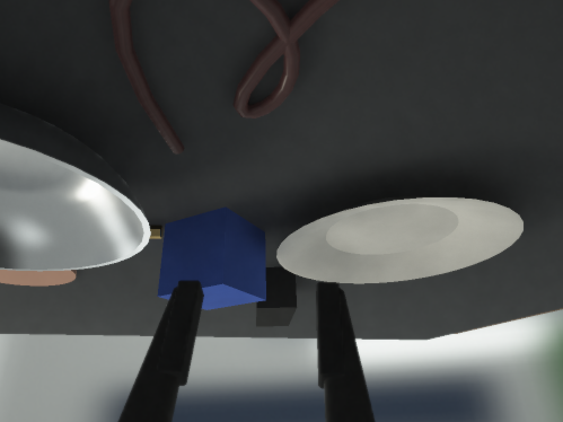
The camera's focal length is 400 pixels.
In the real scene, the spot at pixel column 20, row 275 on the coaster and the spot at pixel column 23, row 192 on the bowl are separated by 6.7 inches, point to point.
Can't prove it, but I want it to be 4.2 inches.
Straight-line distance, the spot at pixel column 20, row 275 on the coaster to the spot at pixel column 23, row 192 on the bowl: 6.7 inches.
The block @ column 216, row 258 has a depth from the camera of 9.5 inches.
